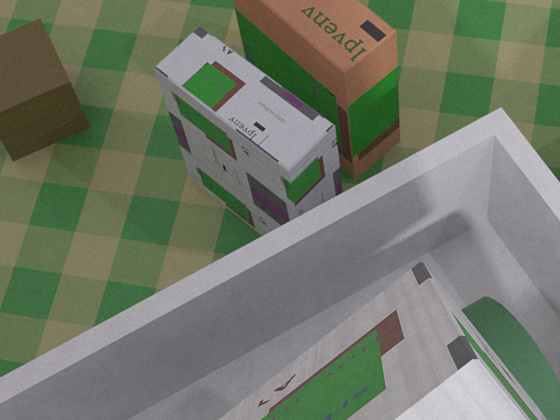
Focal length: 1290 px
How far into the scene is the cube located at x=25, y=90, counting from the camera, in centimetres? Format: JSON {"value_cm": 57.3}
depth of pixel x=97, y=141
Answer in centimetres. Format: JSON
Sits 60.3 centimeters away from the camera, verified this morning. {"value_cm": 60.3}
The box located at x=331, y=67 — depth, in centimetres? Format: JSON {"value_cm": 51}
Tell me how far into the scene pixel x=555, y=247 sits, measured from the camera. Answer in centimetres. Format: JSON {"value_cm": 49.6}
